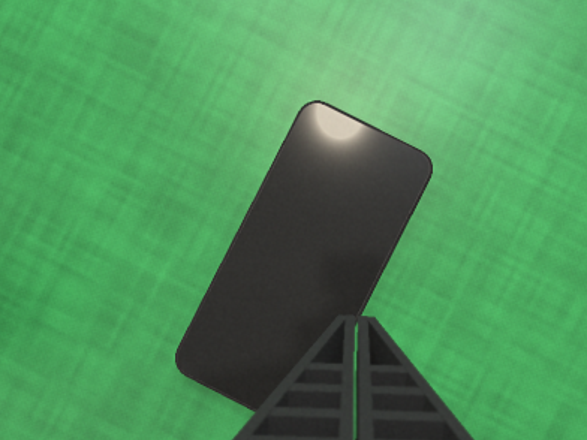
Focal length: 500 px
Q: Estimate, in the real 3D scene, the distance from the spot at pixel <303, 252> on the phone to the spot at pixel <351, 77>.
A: 9 cm
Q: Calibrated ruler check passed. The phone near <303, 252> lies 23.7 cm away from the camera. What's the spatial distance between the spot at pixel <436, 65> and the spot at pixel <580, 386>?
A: 17.1 cm
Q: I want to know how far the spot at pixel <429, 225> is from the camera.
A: 23.9 cm
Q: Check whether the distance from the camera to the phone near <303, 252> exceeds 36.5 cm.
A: No
